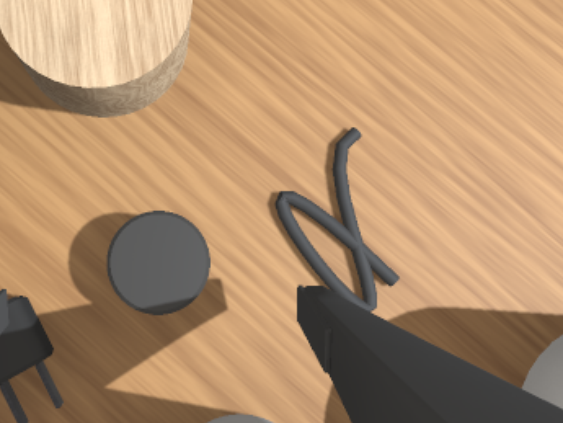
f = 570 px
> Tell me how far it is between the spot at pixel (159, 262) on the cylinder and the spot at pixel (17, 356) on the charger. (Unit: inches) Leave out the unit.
2.1
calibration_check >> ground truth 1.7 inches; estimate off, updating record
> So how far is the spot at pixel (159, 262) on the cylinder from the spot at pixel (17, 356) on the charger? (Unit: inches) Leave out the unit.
1.7
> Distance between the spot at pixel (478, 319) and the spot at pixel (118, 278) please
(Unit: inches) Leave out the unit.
4.2
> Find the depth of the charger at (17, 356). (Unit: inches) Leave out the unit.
5.4
